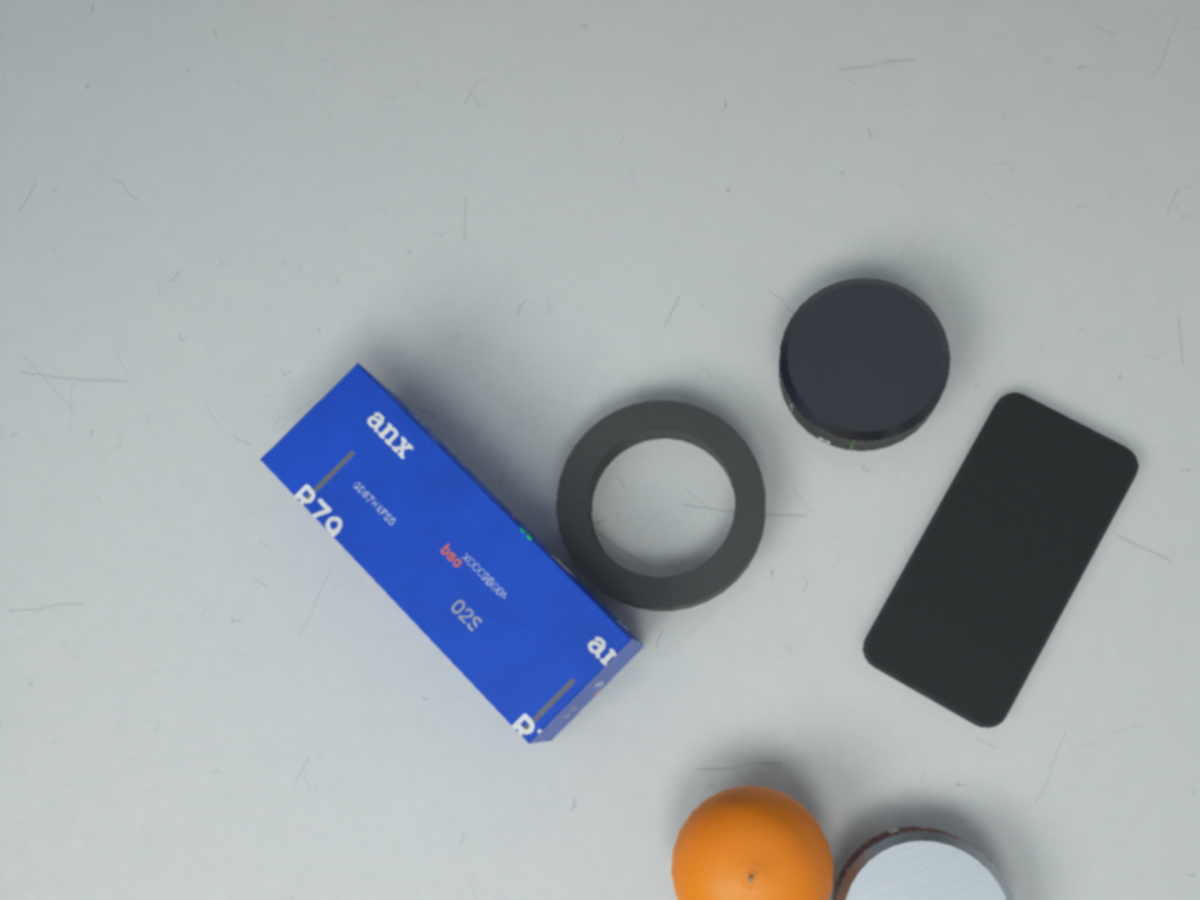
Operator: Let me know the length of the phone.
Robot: Around 159 mm, longest side.
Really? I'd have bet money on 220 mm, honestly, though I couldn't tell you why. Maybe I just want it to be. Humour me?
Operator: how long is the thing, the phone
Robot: Roughly 159 mm at its longest.
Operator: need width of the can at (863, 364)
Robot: About 84 mm across.
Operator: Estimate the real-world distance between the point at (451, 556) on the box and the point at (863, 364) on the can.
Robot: It comes to 226 mm.
